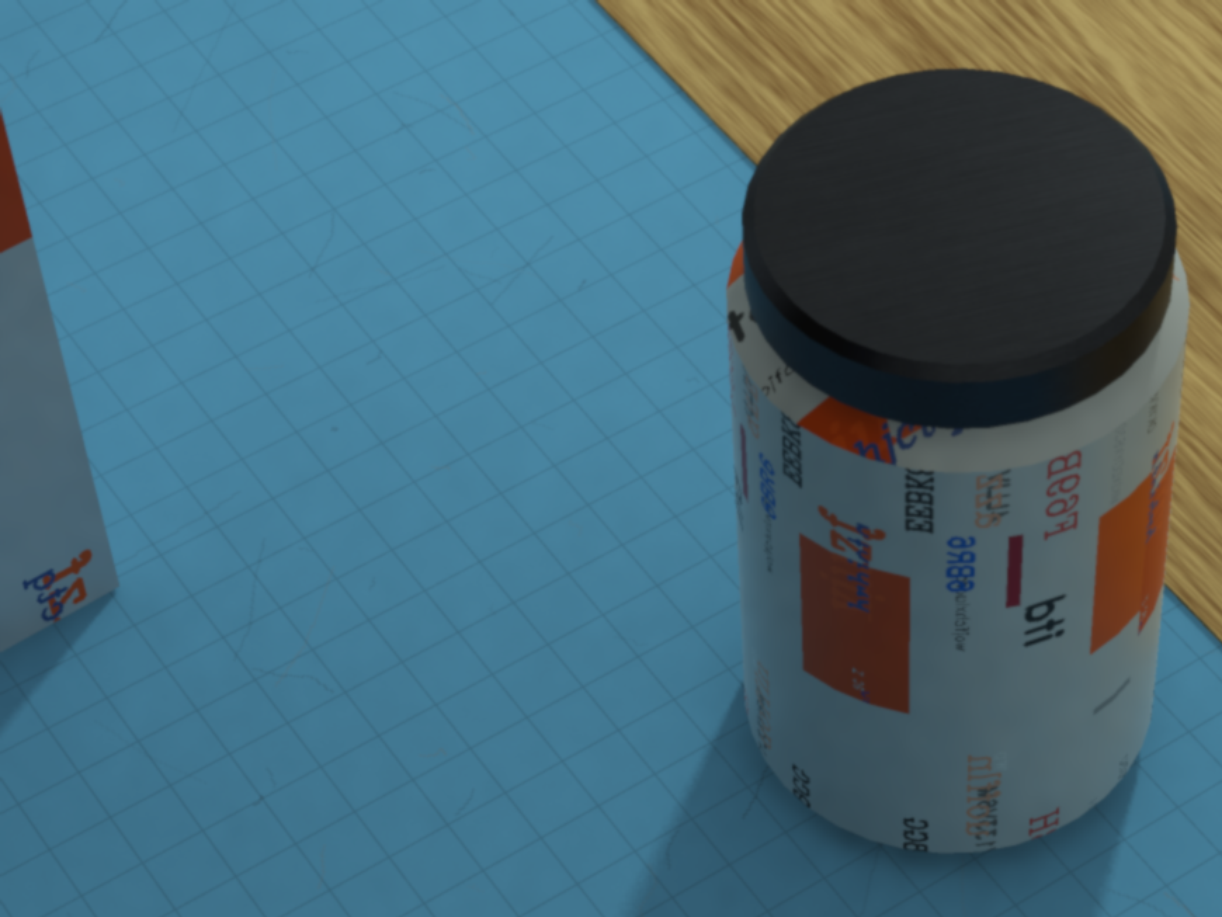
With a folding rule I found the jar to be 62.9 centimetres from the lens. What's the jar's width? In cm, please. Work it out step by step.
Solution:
Distance ≈ 62.9 cm (from the question)
Edge pixels: (733, 461), (1174, 461)
Size in pixels = 1174 - 733 = 441 px
Focal length ≈ 3770 px
Physical size = distance · size in pixels / focal length = 62.9 · 441 / 3770 = 7.4 cm
